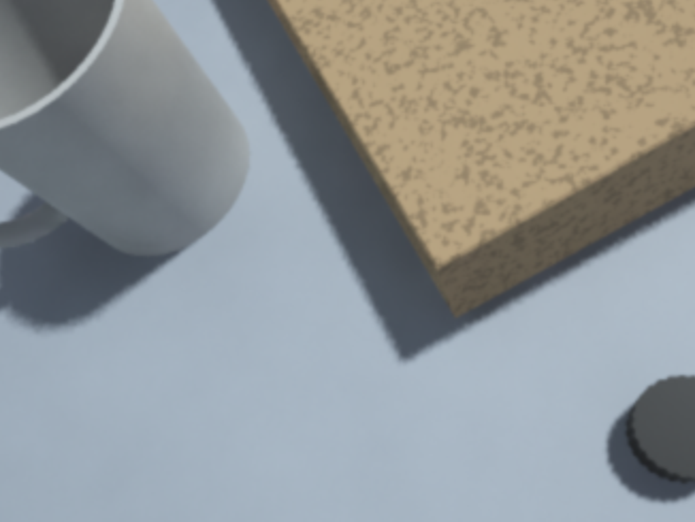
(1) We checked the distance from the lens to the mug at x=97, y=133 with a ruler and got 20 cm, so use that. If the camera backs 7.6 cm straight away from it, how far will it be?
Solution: 27.6 cm.
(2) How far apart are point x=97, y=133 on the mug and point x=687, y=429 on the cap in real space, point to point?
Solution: 20.1 cm.
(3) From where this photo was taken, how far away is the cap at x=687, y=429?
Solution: 16.3 cm.
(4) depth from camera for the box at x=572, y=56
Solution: 19.1 cm.
